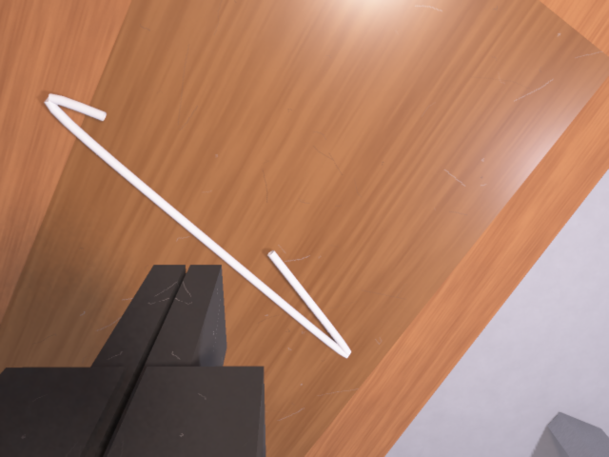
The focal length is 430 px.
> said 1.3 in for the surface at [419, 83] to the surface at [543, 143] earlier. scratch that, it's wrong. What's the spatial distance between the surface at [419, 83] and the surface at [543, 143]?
4.5 in
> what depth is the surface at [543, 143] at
13.2 in
